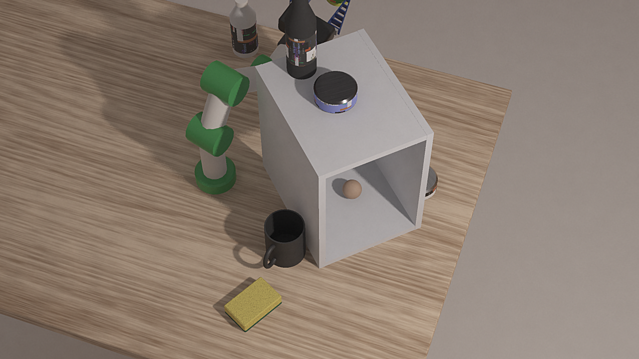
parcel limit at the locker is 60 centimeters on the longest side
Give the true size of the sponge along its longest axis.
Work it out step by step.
Distance: about 211.4 cm
Edges: (232, 320), (272, 288)
Span in pixels = sqrt((272 - 232)^2 + (320 - 288)^2) = 51 px
Focal length: about 1050 px
Physical span = distance * span in pixels / focal length = 211.4 * 51 / 1050 = 10.3 cm
